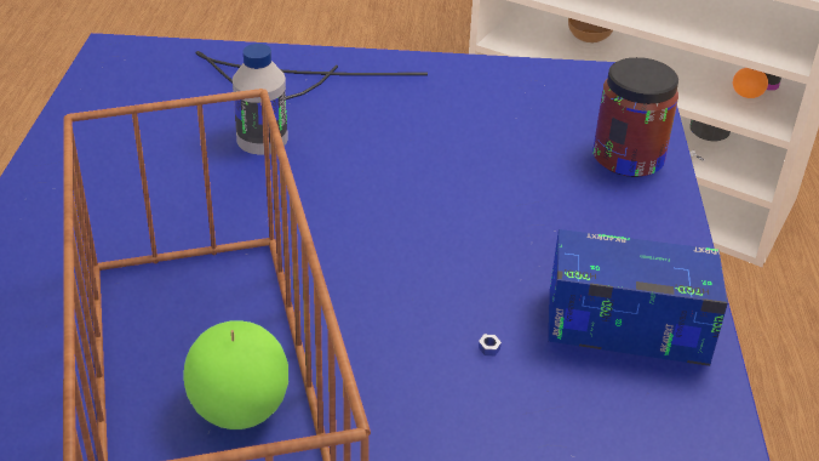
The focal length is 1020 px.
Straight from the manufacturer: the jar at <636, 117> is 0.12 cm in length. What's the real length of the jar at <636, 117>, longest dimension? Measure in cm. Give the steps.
0.12 cm can't be right, so I'll go by the picture.
Depth ≈ 103.6 cm
Edge pixels: (624, 175), (647, 59)
Span in pixels = √((647 - 624)² + (175 - 59)²) = 118 px
Physical span = depth · span in pixels / focal length = 103.6 · 118 / 1020 = 12.0 cm
